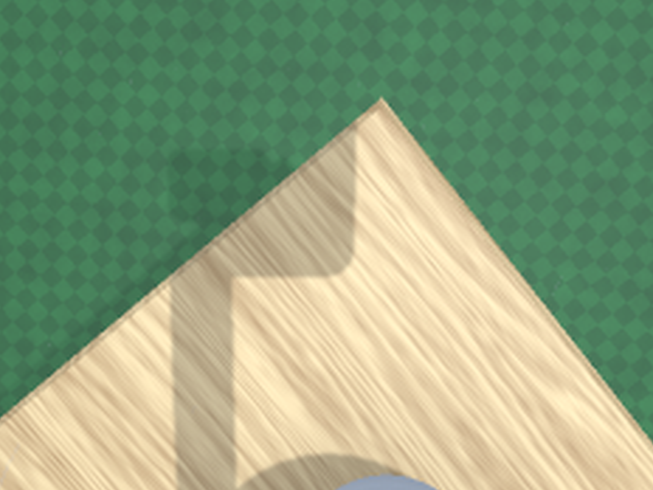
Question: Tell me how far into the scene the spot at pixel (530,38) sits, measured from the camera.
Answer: Roughly 1135mm.

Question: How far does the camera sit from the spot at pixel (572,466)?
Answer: Roughly 259mm.

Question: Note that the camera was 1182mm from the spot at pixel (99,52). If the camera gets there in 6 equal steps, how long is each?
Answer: 197mm.

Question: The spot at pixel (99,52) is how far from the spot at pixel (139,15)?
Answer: Roughly 66mm.

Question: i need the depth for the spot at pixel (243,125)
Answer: Roughly 1172mm.

